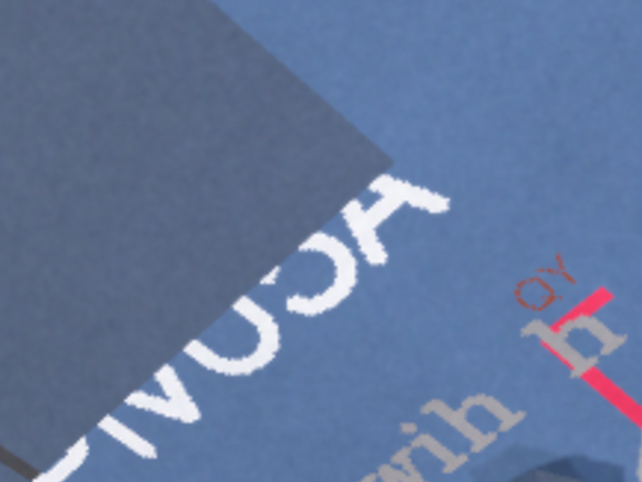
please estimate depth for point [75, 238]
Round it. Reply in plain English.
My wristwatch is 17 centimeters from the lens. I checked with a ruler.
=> Point [75, 238] is at a depth of 23 centimeters.
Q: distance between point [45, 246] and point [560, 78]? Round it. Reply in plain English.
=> Measured point to point, point [45, 246] and point [560, 78] are 10 centimeters apart.
